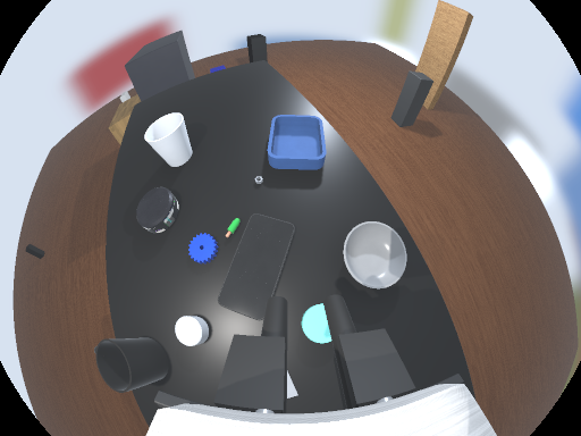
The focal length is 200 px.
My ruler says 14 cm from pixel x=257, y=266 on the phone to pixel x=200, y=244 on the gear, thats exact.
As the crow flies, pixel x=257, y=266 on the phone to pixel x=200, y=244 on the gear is 14 cm.
